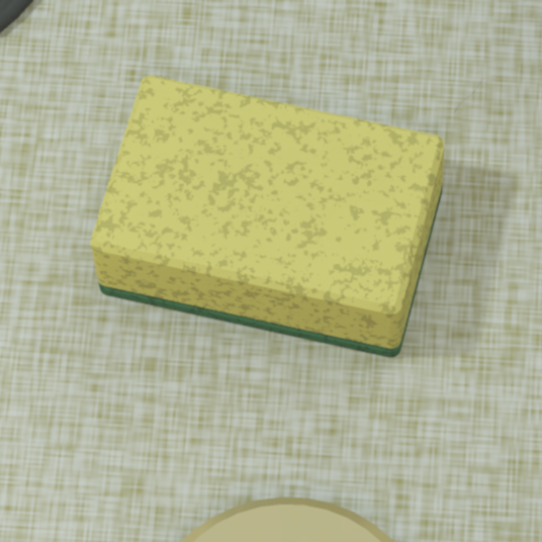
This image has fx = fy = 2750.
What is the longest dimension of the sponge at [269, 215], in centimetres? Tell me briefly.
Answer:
Roughly 10.2cm.
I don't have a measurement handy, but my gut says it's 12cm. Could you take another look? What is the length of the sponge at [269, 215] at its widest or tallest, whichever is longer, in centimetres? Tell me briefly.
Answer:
About 10.2cm, I think.
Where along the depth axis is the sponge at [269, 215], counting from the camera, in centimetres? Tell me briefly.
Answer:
It's about 86cm away.
